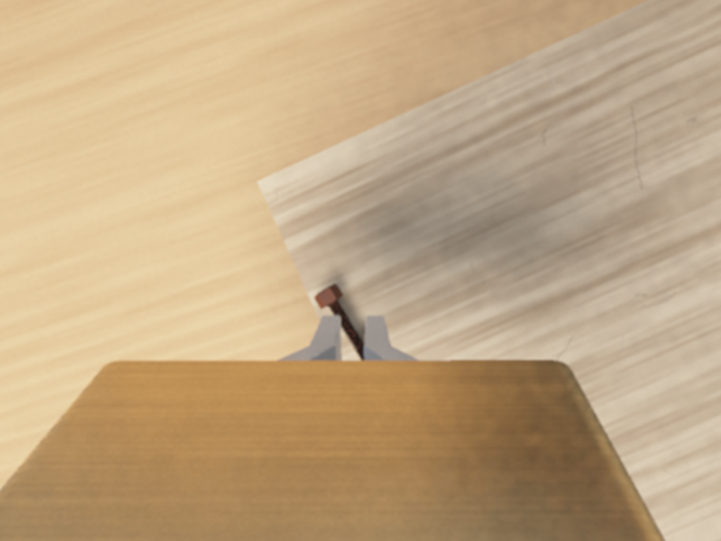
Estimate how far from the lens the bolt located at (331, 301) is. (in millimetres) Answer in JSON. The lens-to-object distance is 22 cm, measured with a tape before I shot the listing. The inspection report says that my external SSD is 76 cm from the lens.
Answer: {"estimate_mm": 220}
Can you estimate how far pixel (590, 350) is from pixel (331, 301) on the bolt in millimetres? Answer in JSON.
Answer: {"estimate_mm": 104}
